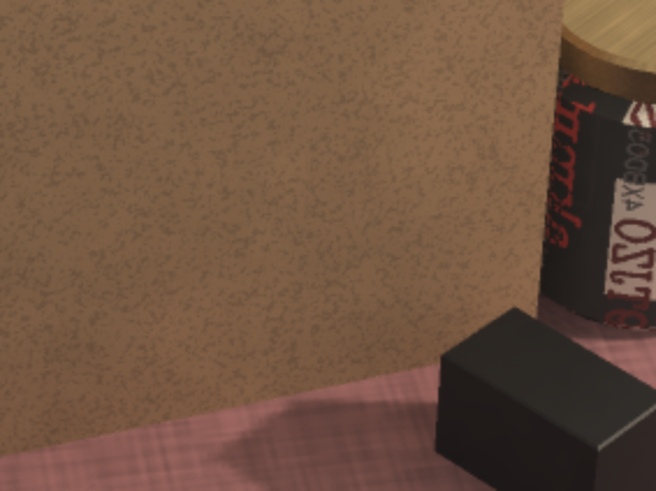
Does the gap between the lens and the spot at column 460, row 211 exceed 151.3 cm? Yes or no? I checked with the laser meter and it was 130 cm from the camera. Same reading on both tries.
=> no
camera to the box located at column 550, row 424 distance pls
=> roughly 124 cm
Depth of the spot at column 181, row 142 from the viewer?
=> roughly 122.8 cm
